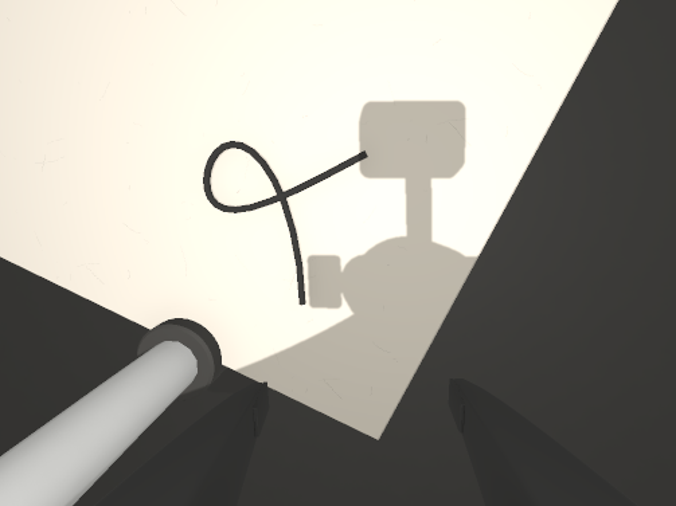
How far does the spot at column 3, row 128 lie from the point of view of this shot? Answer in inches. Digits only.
15.8
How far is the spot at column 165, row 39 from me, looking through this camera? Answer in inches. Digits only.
13.8
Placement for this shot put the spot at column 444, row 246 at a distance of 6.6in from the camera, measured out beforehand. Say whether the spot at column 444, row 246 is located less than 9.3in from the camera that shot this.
Yes
